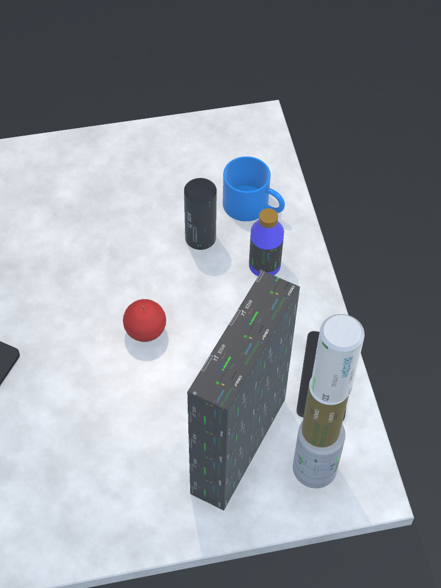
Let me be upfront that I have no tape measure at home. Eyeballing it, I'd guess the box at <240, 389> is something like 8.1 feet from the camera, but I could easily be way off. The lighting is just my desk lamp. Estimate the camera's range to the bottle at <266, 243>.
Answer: 5.5 feet
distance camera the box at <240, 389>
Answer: 4.2 feet
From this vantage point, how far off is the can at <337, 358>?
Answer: 4.1 feet
